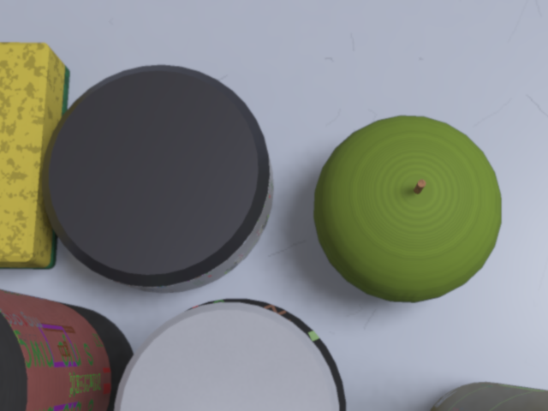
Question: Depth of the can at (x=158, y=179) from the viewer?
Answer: ~27.6 centimetres

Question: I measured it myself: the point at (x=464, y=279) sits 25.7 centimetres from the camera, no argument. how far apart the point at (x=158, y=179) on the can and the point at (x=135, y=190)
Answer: ~0.9 centimetres

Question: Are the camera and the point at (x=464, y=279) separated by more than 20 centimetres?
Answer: yes

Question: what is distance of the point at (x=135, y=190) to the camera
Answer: ~27.7 centimetres

